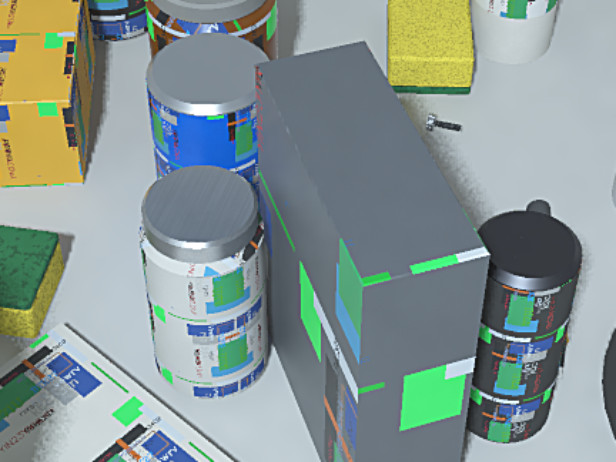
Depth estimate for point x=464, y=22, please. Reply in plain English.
93.4 cm, roughly.
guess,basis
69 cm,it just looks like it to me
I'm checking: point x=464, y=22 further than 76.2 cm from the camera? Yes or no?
Yes
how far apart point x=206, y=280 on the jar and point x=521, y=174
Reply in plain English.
Looks like 28.5 cm.
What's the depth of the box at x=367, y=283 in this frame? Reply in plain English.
It's about 55 cm away.
